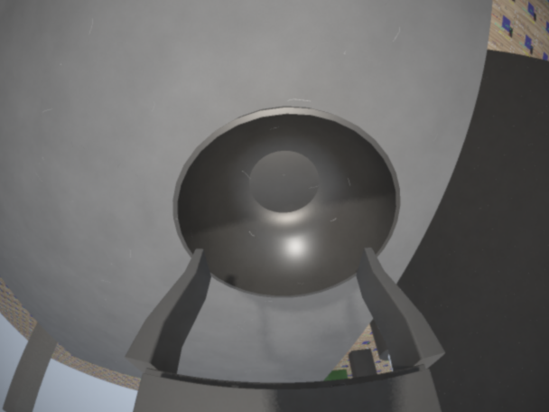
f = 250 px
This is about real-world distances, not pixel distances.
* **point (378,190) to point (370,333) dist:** 185.2 cm
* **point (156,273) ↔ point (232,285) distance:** 13.6 cm
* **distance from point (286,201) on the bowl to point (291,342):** 27.3 cm
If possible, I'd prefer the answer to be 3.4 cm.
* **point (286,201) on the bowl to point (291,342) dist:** 27.3 cm
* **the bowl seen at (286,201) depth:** 20.4 cm
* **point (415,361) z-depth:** 7.1 cm
